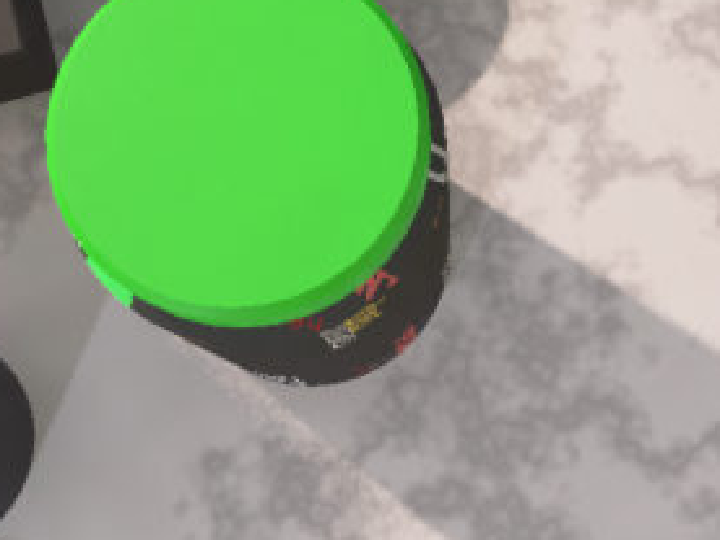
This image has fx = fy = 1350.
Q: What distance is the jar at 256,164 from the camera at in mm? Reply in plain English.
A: The camera is 242 millimeters from the jar at 256,164.
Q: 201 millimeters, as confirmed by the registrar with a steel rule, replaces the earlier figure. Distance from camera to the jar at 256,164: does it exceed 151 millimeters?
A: Yes.
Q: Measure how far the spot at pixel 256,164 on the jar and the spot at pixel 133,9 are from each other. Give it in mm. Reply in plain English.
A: I get 31 millimeters.
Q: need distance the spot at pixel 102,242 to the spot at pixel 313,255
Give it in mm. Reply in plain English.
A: I get 31 millimeters.
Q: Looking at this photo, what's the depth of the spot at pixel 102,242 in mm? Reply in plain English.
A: 201 millimeters from the camera.
